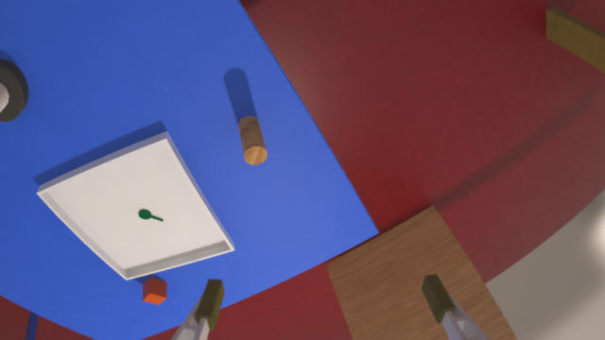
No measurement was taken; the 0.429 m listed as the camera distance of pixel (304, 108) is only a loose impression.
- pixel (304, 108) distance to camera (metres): 0.456
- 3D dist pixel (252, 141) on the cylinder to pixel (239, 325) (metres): 2.514
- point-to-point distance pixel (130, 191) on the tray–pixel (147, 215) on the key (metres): 0.061
